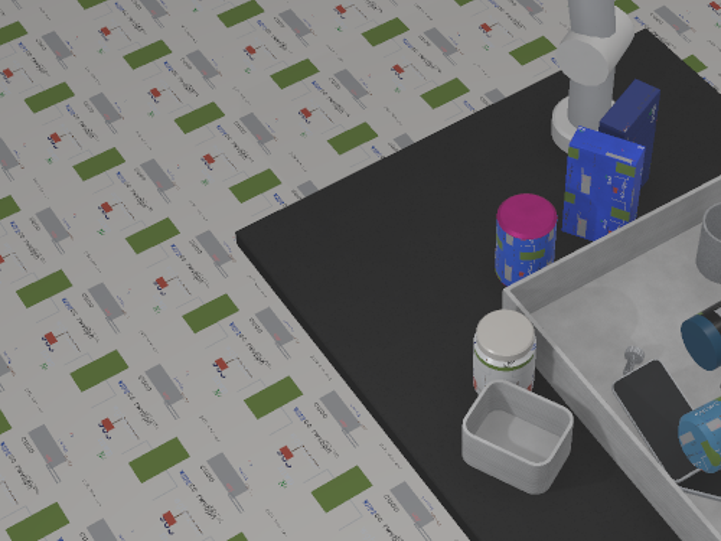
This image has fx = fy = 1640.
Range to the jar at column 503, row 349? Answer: The depth is 1.88m.
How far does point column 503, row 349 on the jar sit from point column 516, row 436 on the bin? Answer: approx 0.11m
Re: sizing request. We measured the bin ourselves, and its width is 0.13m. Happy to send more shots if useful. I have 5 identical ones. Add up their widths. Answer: Going by the figure you gave, it's 0.65m.
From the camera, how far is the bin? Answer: 2m from the camera.
